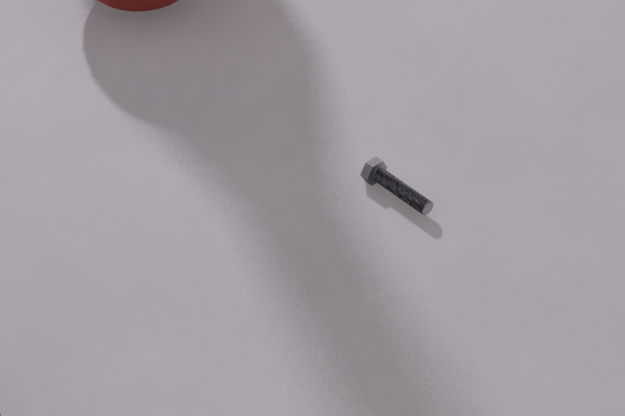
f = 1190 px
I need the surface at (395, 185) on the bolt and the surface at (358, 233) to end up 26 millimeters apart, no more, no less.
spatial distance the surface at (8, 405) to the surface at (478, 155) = 202 millimeters.
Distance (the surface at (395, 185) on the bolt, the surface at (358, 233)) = 24 millimeters.
